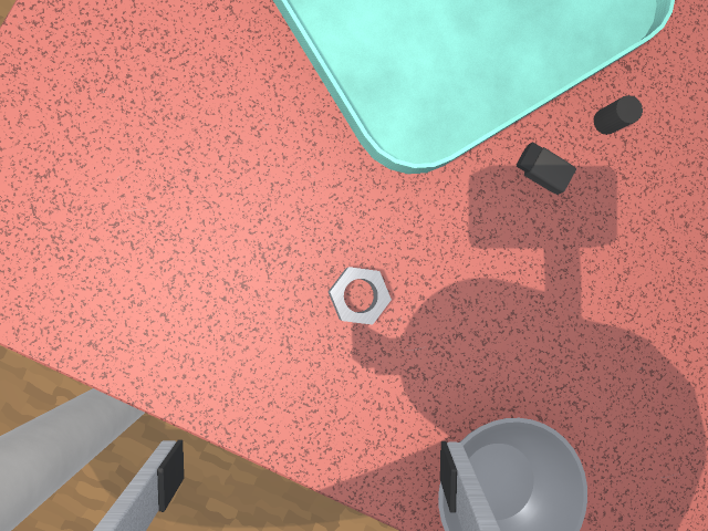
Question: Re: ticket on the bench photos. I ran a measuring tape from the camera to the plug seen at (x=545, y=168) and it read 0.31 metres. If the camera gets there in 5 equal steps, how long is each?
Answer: 0.062 metres

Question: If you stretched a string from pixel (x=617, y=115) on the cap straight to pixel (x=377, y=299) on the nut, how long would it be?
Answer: Around 0.161 metres

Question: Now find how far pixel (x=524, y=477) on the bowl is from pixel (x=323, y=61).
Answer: Around 0.245 metres

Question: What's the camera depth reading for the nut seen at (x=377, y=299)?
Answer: Around 0.291 metres

